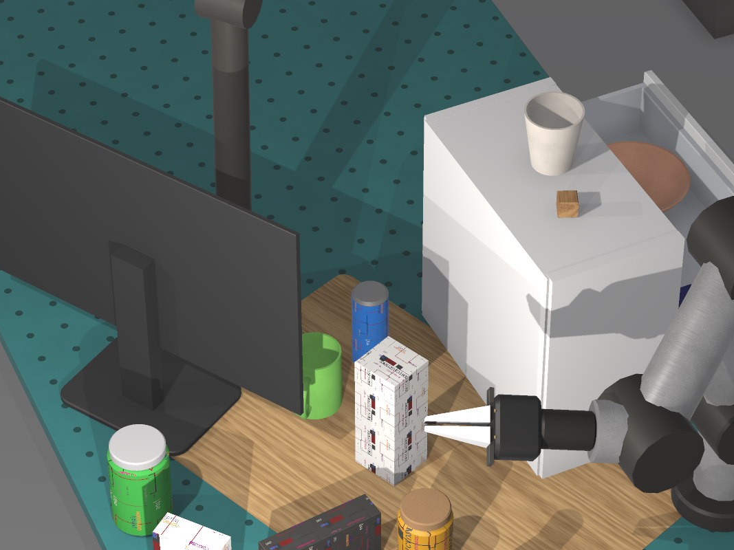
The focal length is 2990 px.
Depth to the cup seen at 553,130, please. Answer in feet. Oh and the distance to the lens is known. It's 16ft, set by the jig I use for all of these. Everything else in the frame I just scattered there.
16ft

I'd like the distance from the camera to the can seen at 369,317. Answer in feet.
17ft

